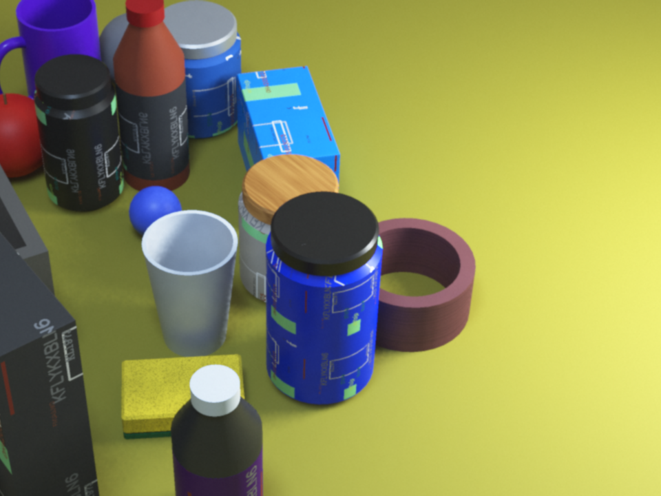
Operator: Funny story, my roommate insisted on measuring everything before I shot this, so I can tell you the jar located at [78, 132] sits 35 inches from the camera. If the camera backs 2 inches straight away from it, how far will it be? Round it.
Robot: It works out to 37 inches.
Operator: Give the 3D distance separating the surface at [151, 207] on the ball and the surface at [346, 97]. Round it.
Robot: I get 8 inches.
